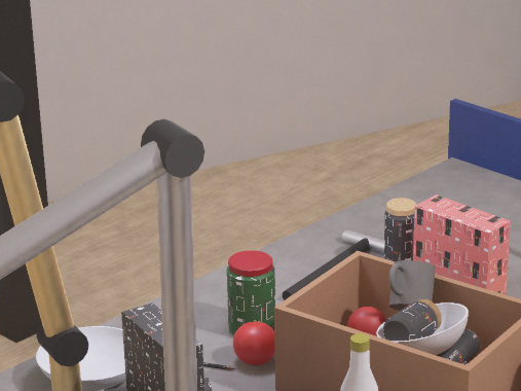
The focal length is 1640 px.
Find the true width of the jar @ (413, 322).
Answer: 6 centimetres.
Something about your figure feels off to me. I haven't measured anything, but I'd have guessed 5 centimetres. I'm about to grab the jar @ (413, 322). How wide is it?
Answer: 6 centimetres.
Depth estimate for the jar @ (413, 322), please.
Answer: 272 centimetres.
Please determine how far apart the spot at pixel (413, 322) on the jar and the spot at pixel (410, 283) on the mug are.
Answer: 12 centimetres.
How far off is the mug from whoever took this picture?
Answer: 283 centimetres.
